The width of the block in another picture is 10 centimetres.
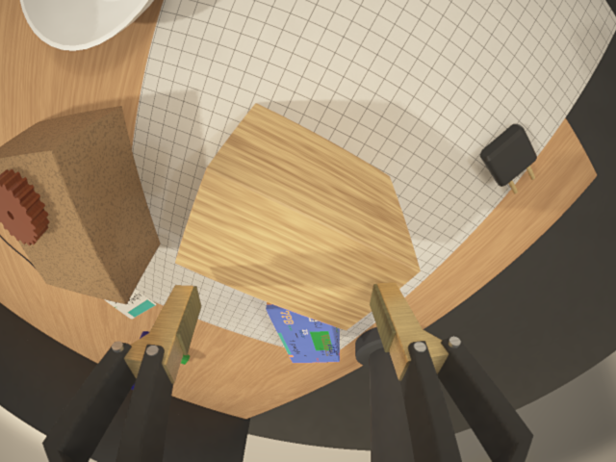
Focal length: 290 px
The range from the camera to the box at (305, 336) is 26 centimetres.
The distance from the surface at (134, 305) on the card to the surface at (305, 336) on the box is 24 centimetres.
